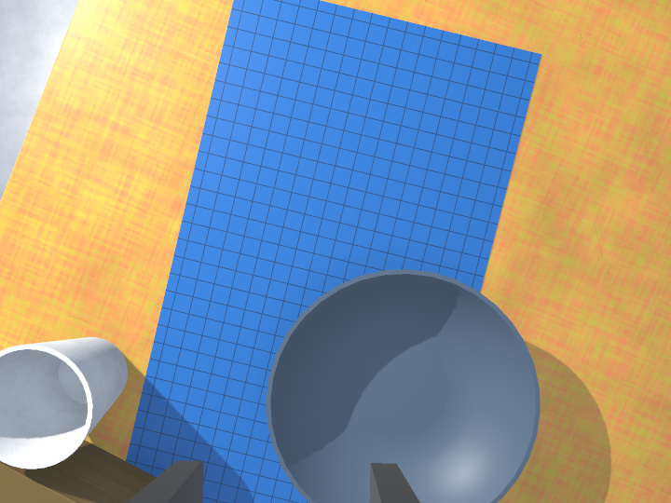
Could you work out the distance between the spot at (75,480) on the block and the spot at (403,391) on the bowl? 0.23 meters
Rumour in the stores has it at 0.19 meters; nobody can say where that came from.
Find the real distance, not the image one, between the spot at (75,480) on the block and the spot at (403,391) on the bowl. 0.23 meters
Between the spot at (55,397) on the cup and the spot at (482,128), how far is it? 0.37 meters
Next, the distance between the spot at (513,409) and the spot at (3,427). 0.33 meters
